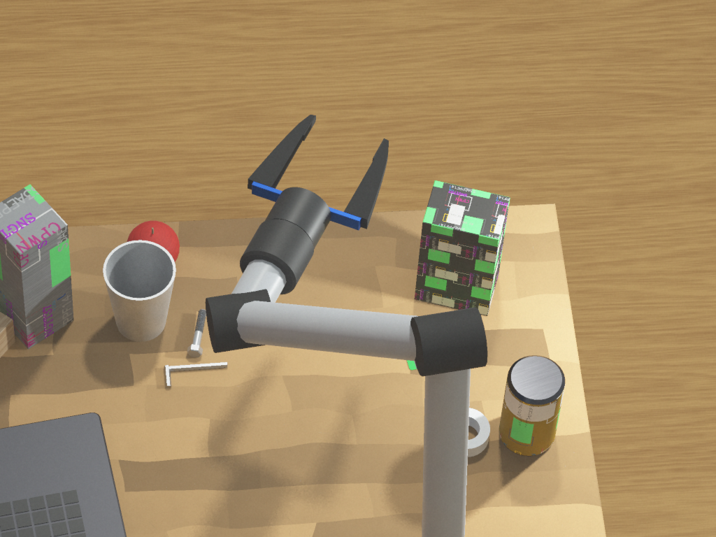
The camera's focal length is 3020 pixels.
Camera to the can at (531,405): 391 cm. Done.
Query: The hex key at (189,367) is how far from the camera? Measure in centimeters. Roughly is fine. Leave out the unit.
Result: 407
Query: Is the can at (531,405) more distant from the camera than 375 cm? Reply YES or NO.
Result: YES
